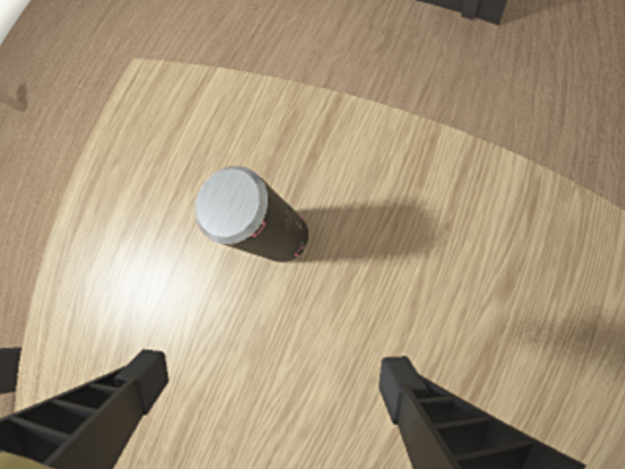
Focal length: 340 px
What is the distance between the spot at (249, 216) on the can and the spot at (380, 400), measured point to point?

Just about 21.7 cm.

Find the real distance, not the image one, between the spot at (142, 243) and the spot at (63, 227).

Around 17 cm, point to point.

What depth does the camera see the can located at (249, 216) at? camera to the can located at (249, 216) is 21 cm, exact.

Using the given value, 21 cm.

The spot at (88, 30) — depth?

It's 181 cm away.

